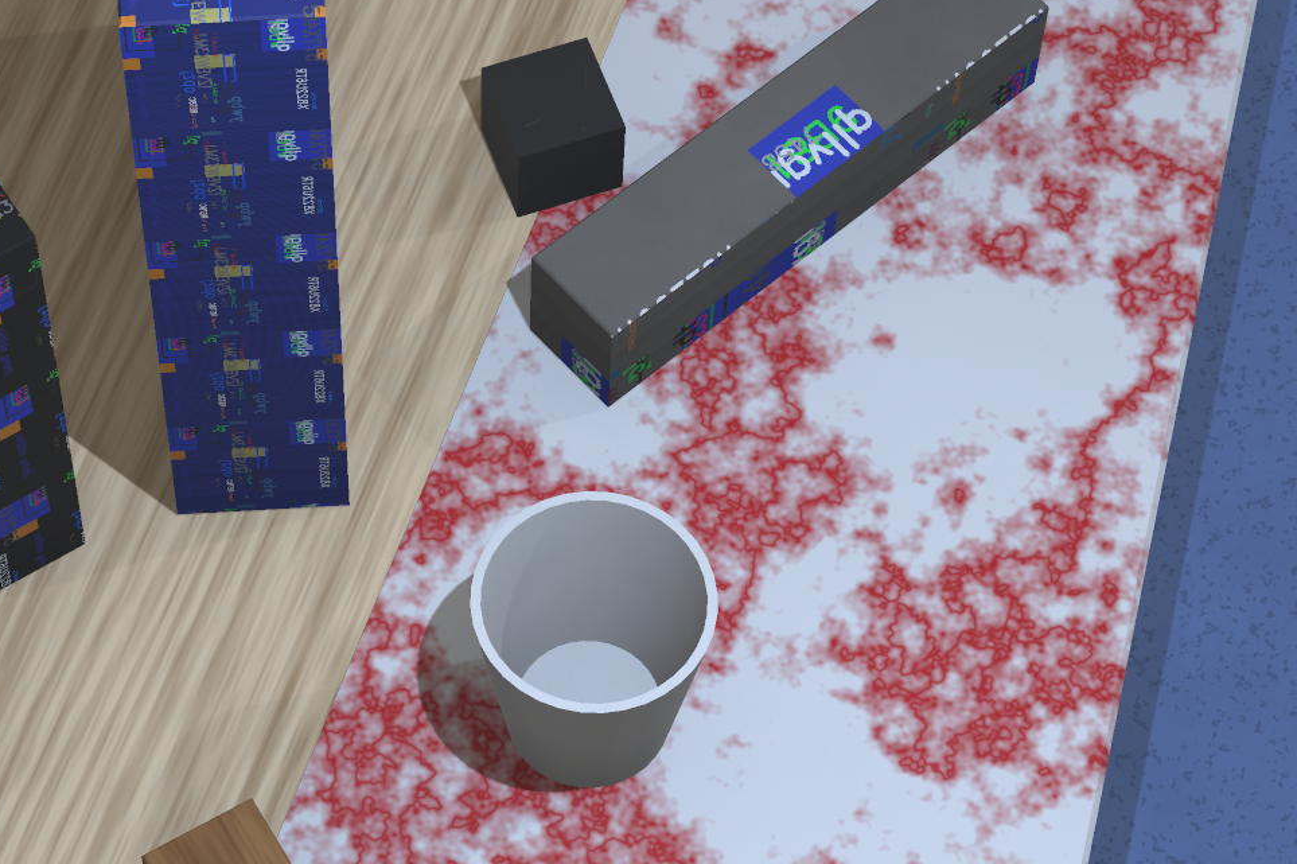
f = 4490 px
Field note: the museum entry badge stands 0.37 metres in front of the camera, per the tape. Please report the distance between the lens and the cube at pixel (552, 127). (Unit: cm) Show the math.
Actual size ≈ 4.5 cm
Edges: (488, 145), (616, 107)
Apparent size = √((616 − 488)² + (145 − 107)²) = 134 px
Depth = focal length × actual size / apparent size = 4490 × 4.5 / 134 = 150.8 cm
